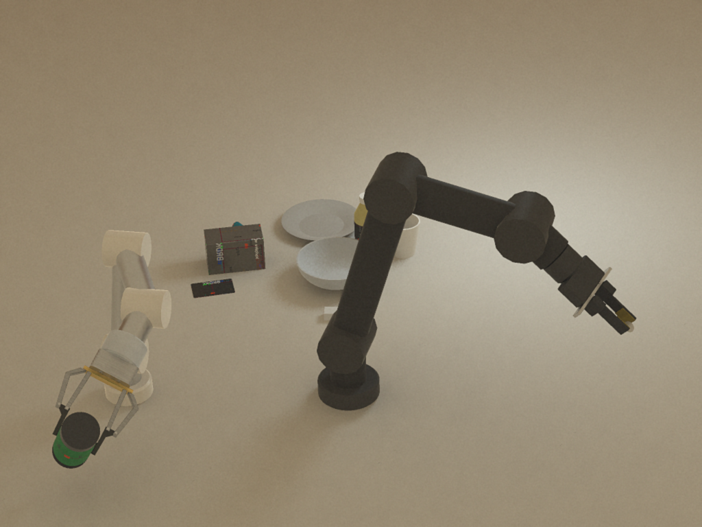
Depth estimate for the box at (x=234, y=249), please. 3.24 meters
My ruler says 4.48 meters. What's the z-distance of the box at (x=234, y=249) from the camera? 4.48 meters
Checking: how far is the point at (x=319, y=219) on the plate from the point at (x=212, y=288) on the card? 0.47 meters
